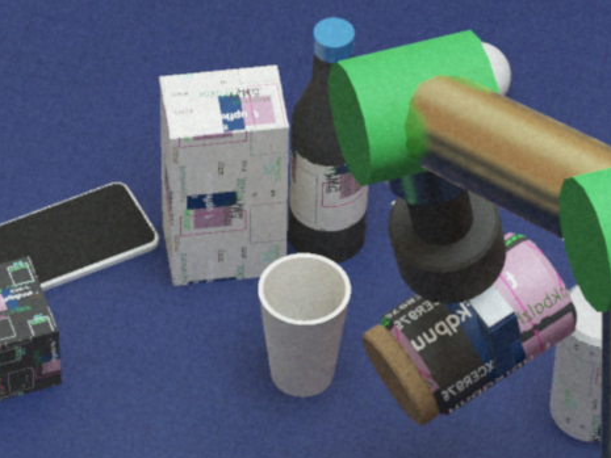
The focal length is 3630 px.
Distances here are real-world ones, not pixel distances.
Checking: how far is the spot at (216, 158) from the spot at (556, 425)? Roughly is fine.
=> The distance from the spot at (216, 158) to the spot at (556, 425) is 1 foot.
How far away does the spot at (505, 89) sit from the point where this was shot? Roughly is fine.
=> The distance between the lens and the spot at (505, 89) is 10 feet.
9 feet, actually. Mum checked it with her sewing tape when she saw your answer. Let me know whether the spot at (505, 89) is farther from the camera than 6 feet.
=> yes
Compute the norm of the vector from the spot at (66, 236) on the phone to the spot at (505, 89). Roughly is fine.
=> The direct distance between the spot at (66, 236) on the phone and the spot at (505, 89) works out to 1 foot.
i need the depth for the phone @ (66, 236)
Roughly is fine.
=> Seen from the camera, the phone @ (66, 236) lies at a depth of 9 feet.
